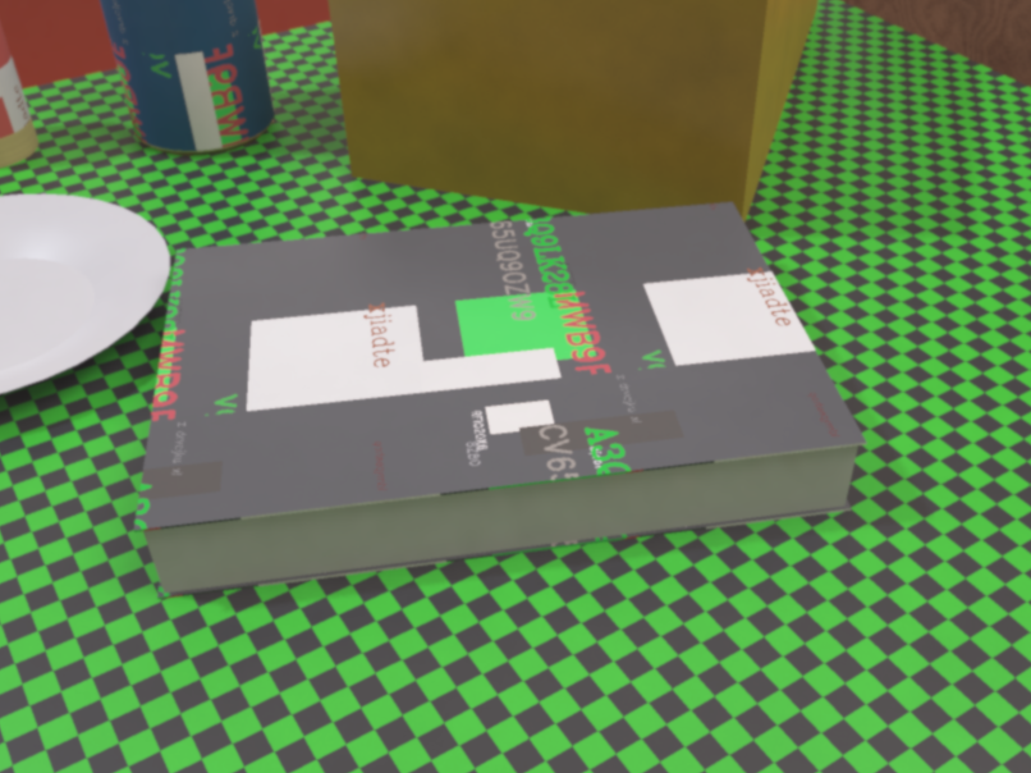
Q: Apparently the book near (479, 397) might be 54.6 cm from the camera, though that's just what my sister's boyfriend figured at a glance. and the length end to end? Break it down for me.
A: Distance from the camera: about 40.6 cm
Edge pixels: (149, 427), (810, 342)
Span in pixels = sqrt((810 - 149)^2 + (427 - 342)^2) = 666 px
Focal length: about 1140 px
Actual span = distance from the camera * span in pixels / focal length = 40.6 * 666 / 1140 = 23.7 cm
